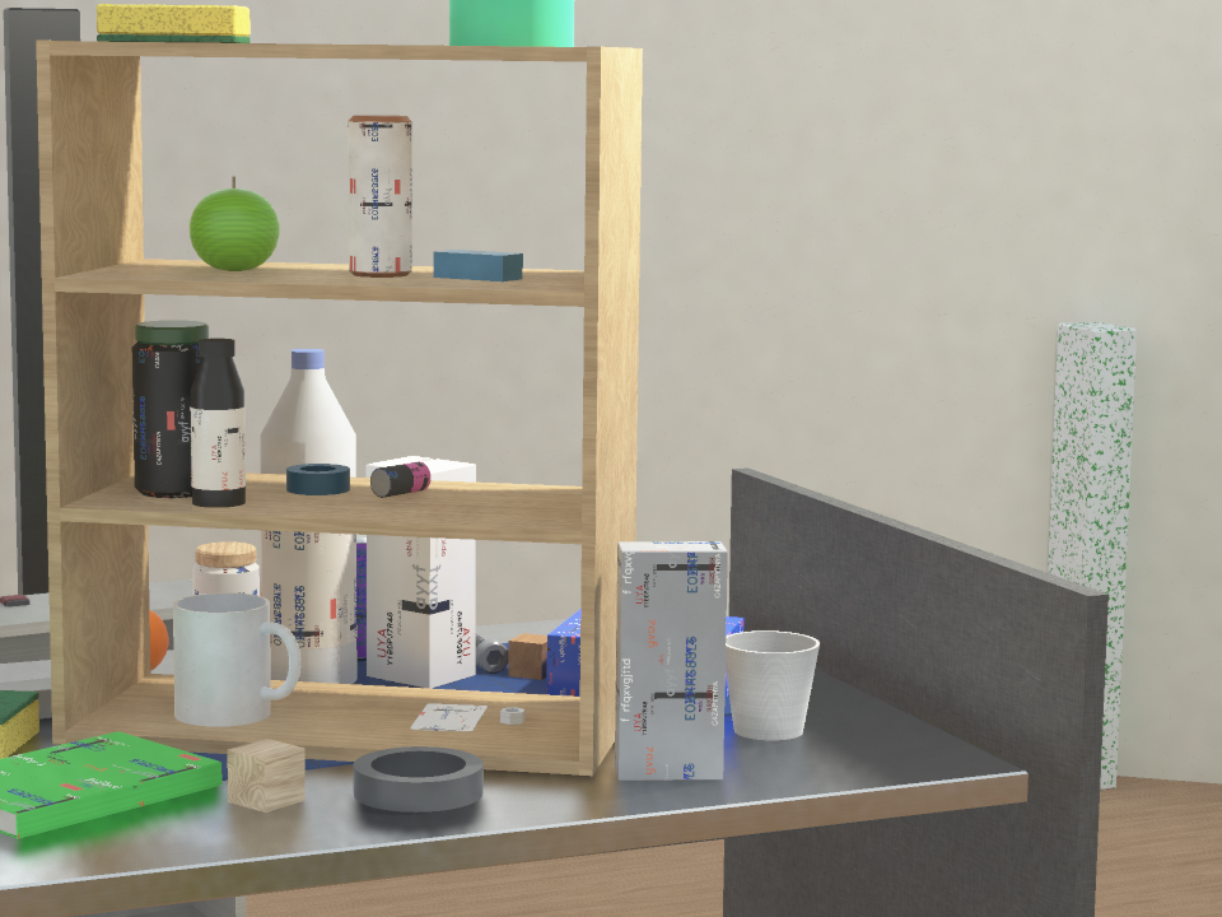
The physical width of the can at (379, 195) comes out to 0.05 m.
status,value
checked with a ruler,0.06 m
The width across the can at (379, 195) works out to 0.06 m.
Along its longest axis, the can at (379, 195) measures 0.16 m.
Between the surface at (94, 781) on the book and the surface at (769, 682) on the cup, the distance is 0.68 m.
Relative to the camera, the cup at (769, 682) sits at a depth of 2.54 m.
